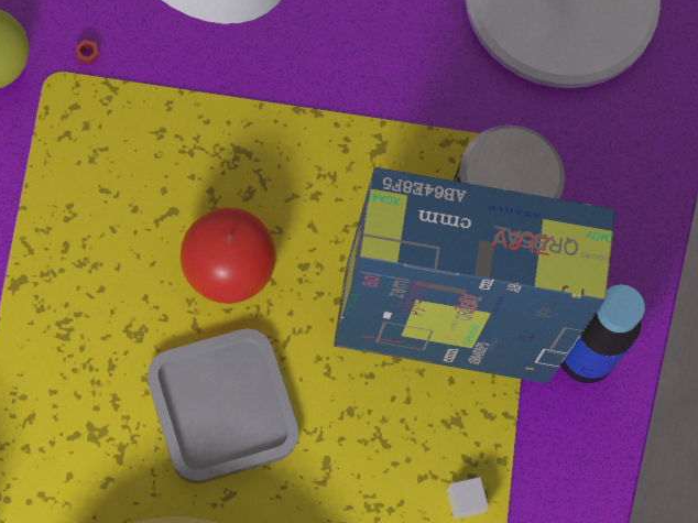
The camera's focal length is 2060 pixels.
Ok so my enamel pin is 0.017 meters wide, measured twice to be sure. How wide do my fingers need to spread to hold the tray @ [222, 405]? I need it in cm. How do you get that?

Depth ≈ 146.8 cm
Opposite edges: (160, 424), (284, 387)
Size in pixels = √((284 − 160)² + (424 − 387)²) = 129 px
Physical size = depth × size in pixels ÷ focal length = 146.8 × 129 ÷ 2060 = 9.2 cm
